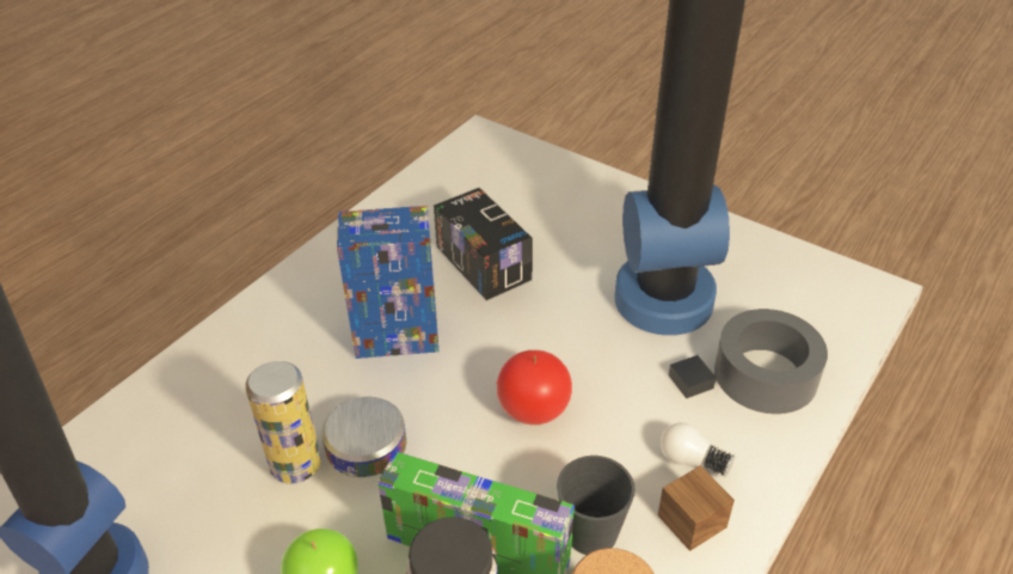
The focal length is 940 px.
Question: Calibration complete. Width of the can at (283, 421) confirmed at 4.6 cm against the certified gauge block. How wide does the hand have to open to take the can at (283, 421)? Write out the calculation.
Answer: Physical size ~ 4.6 cm (given)
So the width is 4.6 cm.
